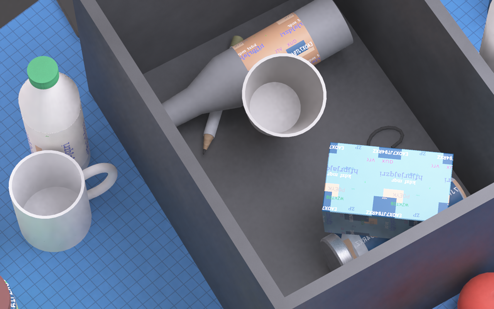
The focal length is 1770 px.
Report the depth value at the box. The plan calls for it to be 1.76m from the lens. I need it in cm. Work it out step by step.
Physical size ~ 12.0 cm
Edge pixels: (325, 187), (449, 198)
Size in the image = sqrt((449 - 325)**2 + (198 - 187)**2) = 124 px
Distance from the camera = focal length * physical size / size in the image = 1770 * 12.0 / 124 = 171.3 cm
